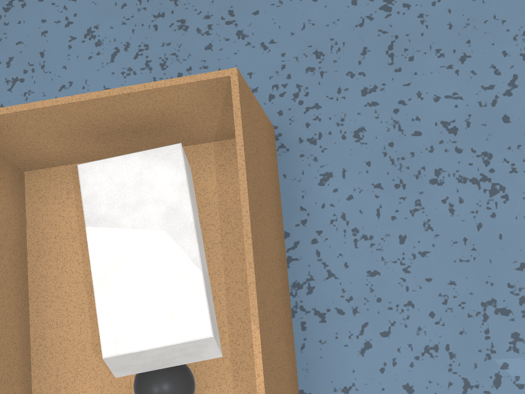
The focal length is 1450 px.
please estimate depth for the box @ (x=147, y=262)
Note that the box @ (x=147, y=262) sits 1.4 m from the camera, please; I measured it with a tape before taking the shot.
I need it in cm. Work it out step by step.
Distance from the camera = 140.0 cm (as stated)
No estimate is needed, so the answer is 140.0 cm.
